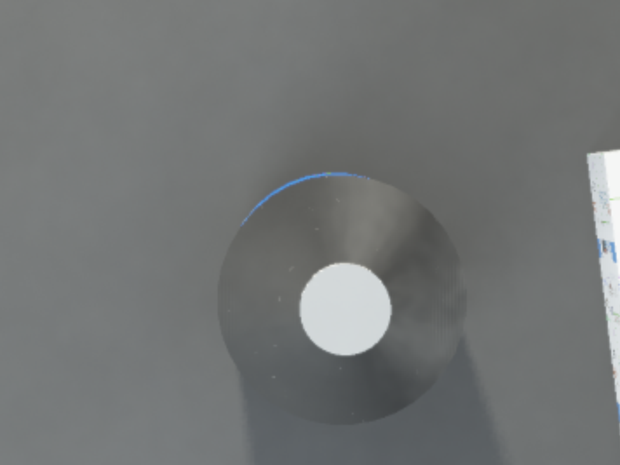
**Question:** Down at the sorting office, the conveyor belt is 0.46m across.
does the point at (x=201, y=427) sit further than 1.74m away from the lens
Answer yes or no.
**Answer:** No

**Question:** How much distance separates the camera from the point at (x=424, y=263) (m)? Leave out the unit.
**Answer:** 1.25

